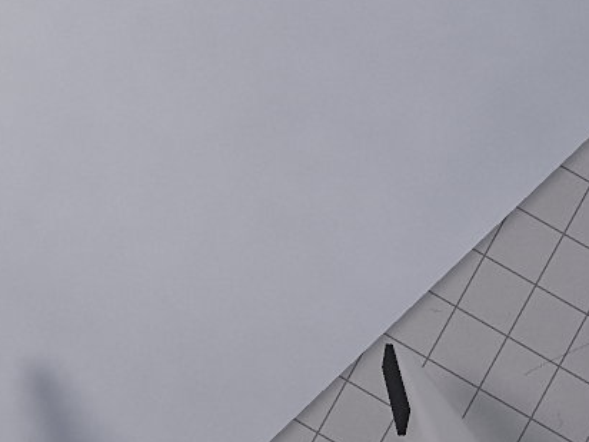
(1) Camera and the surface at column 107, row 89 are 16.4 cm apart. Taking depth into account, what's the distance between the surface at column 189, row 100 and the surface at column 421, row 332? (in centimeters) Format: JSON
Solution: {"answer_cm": 10.5}
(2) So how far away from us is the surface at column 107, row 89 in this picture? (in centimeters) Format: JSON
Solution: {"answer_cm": 16.4}
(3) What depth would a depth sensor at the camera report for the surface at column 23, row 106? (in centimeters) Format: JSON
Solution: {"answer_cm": 16.3}
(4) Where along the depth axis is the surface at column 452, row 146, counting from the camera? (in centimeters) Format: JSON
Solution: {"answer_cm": 17.1}
